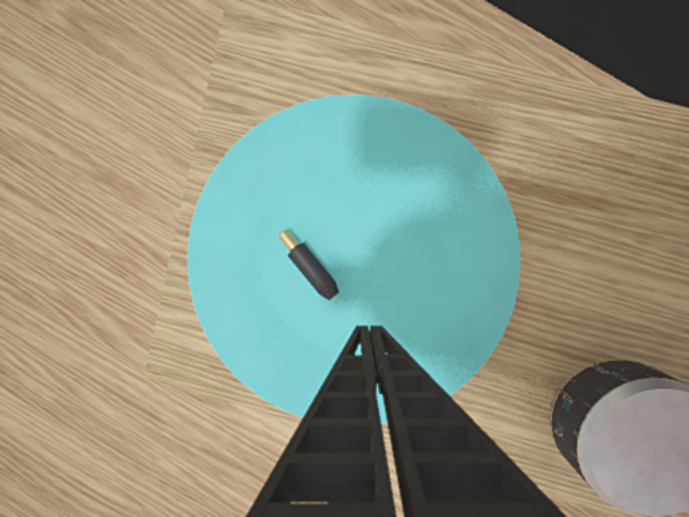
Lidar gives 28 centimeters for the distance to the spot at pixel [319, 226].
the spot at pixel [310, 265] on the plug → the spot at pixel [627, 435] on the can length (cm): 28
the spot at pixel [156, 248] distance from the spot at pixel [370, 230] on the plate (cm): 21
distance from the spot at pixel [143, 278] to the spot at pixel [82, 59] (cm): 21
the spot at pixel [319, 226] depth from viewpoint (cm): 28
